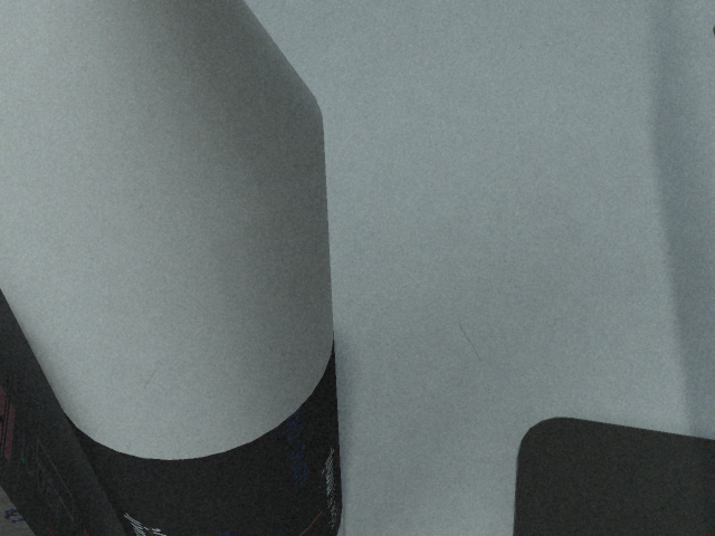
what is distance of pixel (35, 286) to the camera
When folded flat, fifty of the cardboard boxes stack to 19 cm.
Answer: 16 cm
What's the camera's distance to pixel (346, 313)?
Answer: 45 cm
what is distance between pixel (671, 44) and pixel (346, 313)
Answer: 42 cm
